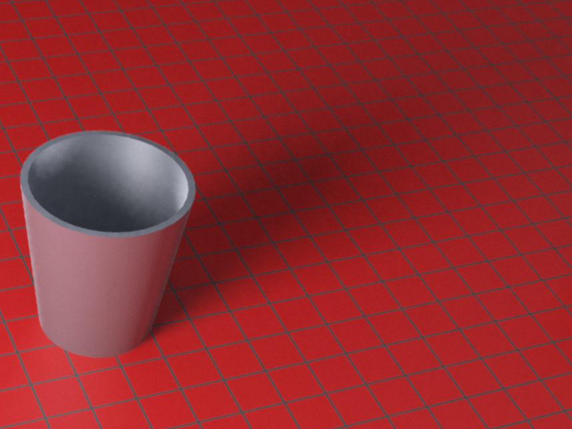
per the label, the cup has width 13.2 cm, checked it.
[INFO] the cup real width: 13.2 cm
